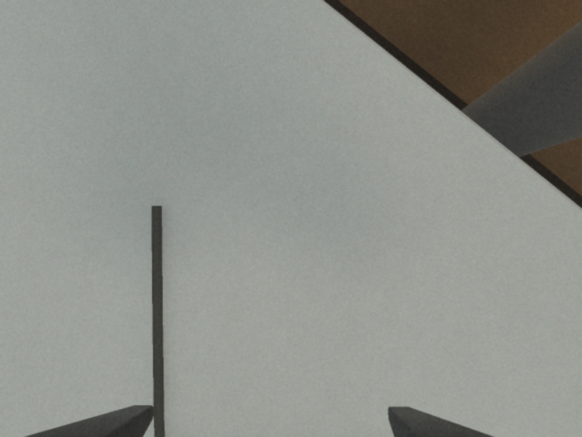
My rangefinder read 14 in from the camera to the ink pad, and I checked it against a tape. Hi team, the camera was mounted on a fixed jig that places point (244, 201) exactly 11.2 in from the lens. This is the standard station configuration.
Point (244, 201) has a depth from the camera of 11.2 in.
